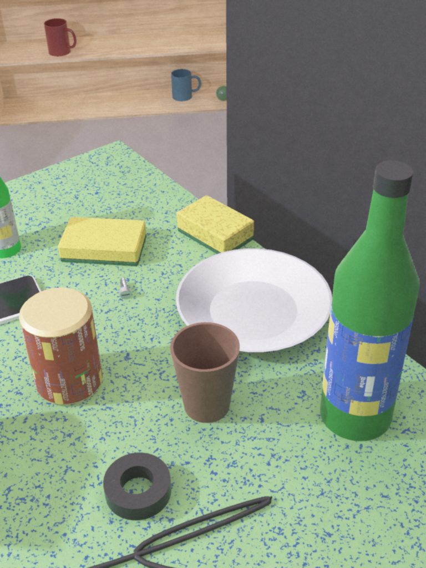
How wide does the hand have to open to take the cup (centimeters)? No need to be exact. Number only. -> 6
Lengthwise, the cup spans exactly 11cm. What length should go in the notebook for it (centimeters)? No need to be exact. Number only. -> 11
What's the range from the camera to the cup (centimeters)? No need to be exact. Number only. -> 87
